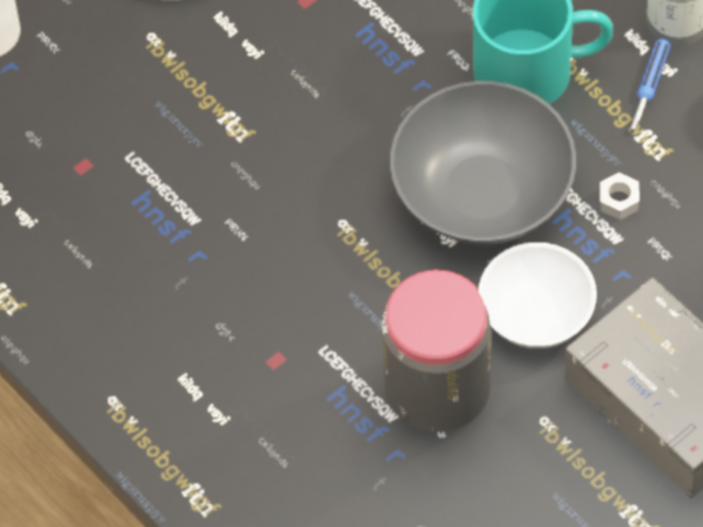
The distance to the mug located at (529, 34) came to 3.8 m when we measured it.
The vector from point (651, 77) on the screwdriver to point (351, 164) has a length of 0.27 m.
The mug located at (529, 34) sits 3.8 m from the camera.
